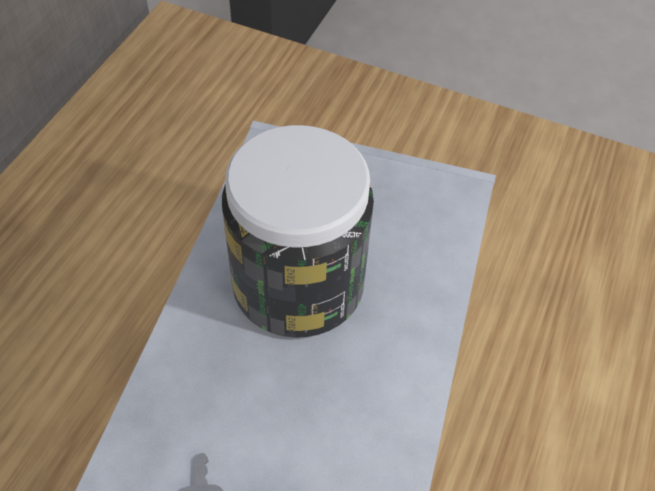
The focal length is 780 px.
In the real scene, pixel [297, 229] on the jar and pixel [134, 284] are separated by 42.6 cm, point to point.
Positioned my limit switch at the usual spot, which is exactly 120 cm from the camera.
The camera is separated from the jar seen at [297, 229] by 40.4 cm.
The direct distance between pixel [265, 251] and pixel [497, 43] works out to 173.5 cm.
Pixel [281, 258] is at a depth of 41.7 cm.
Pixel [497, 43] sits 200.4 cm from the camera.
